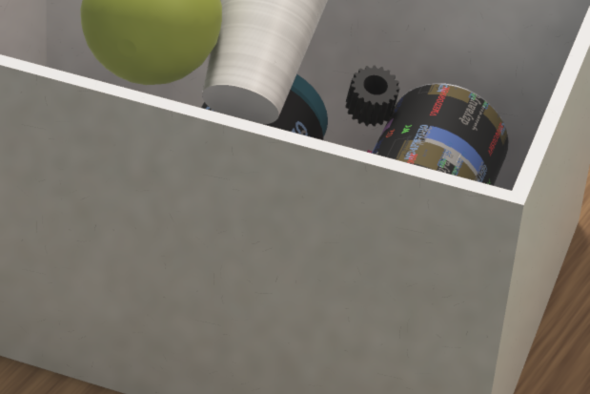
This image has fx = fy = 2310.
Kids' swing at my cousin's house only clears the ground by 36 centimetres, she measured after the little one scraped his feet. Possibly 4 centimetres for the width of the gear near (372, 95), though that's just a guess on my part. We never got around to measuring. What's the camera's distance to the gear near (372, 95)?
roughly 138 centimetres
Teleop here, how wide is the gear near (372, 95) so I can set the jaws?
roughly 3 centimetres
